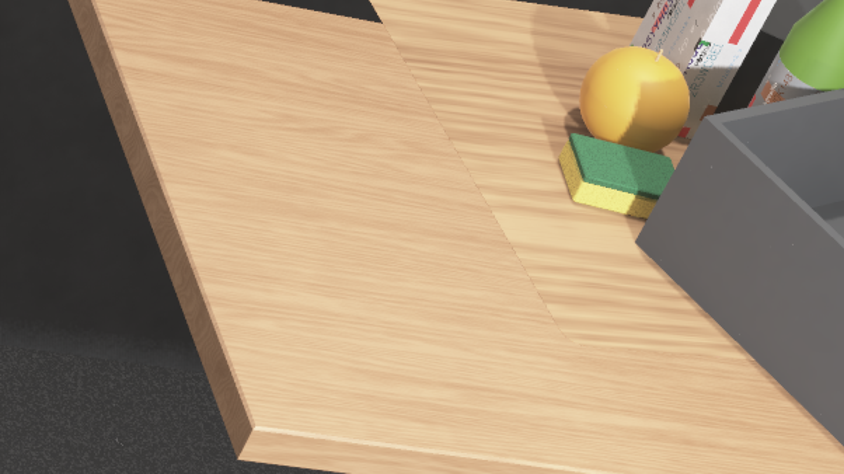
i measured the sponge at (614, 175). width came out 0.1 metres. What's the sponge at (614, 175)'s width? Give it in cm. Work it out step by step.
Actual size = 10.0 cm, as given
No estimate is needed, so the answer is 10.0 cm.
